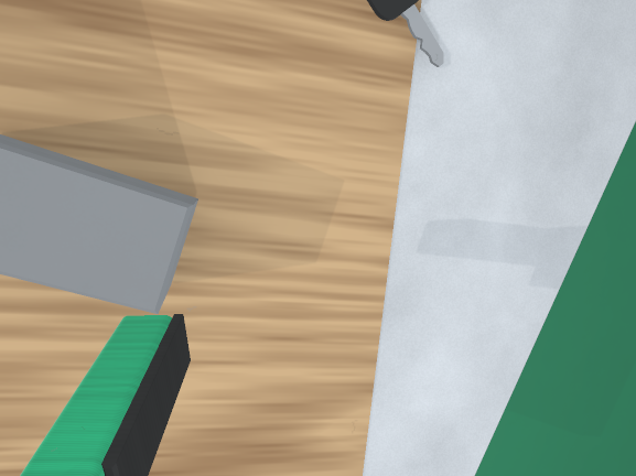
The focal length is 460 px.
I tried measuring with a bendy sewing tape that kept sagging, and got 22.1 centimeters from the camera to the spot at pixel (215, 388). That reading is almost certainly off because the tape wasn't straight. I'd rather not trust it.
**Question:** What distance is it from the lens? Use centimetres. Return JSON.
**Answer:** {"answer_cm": 17.6}

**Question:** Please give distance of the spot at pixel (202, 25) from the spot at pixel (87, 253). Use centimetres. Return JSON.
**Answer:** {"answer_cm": 8.7}

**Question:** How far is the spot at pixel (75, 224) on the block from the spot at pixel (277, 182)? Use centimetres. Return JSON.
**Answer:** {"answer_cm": 7.1}

